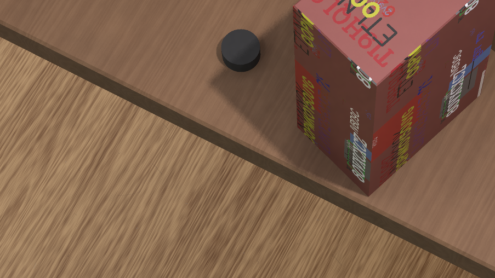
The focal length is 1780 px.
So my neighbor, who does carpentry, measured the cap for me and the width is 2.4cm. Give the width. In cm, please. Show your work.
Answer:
Actual span ≈ 2.4 cm, as given
No estimate is needed, so the answer is 2.4 cm.
